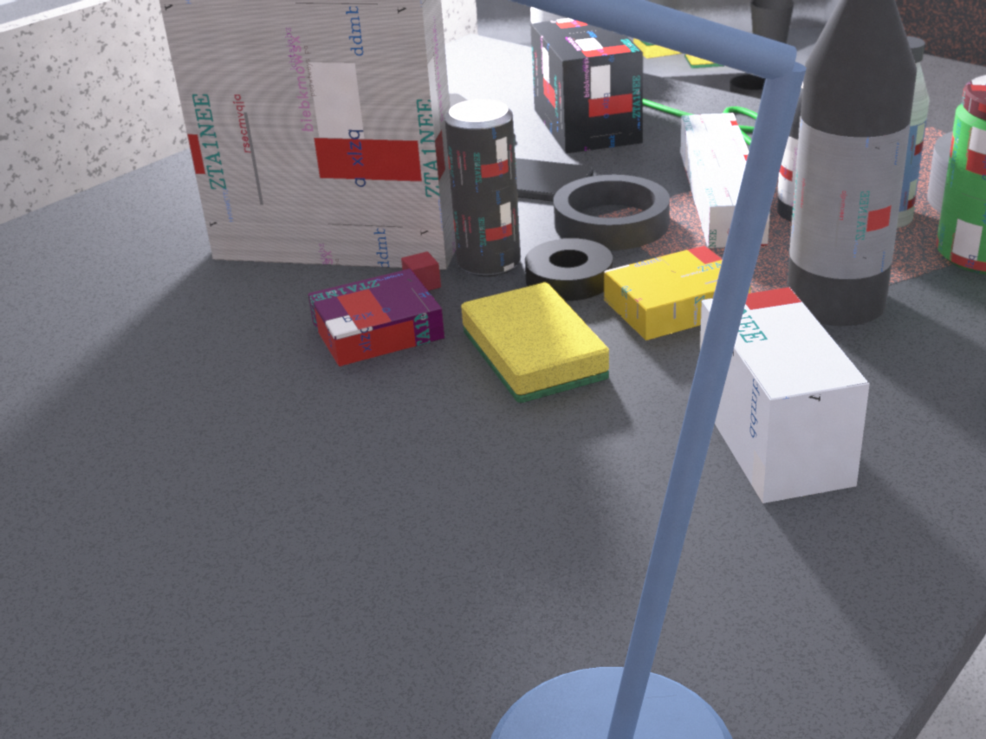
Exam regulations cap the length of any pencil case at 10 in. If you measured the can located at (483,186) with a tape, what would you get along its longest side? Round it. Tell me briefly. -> Somewhere around 6 in.
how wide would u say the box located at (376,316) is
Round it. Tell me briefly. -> Maybe 4 in.
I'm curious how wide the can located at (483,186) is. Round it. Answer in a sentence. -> I'd put it at 2 in.
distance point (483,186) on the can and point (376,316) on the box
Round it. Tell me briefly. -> Roughly 5 in.
